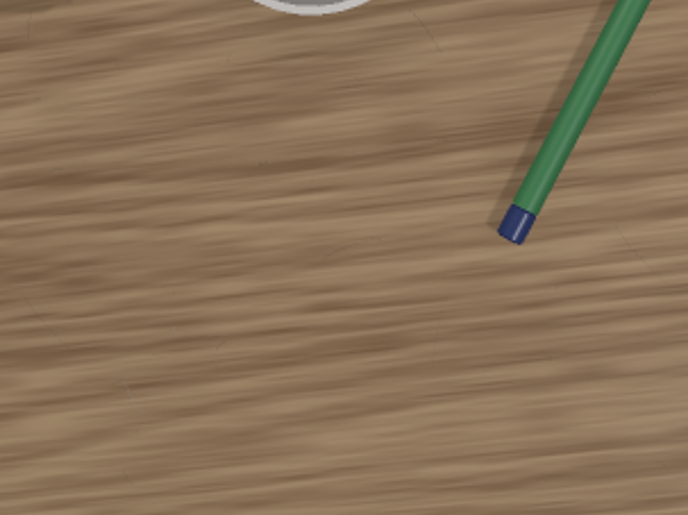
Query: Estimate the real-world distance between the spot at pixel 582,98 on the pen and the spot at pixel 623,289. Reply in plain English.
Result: 0.073 meters or so.
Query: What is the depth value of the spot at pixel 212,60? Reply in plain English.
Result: 0.427 meters, roughly.
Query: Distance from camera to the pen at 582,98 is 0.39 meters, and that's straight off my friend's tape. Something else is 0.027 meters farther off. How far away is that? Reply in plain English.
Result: That would be 0.417 meters.
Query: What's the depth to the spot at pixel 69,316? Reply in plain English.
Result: The camera is 0.445 meters from the spot at pixel 69,316.
